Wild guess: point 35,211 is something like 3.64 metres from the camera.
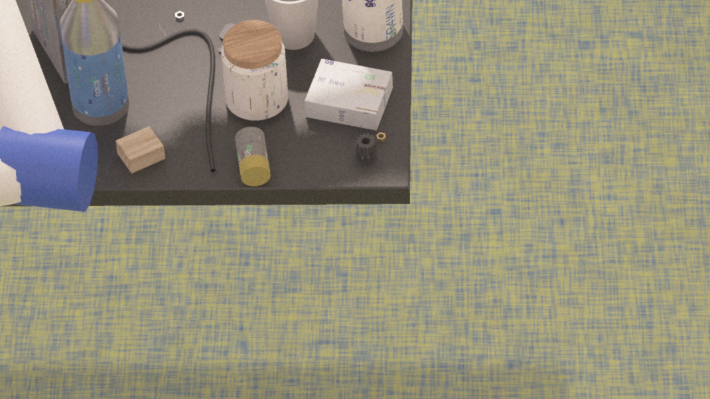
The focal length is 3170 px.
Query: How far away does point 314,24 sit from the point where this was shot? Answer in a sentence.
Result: Relative to the camera, point 314,24 sits at a depth of 3.67 metres.
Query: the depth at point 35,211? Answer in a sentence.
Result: Seen from the camera, point 35,211 lies at a depth of 4.46 metres.
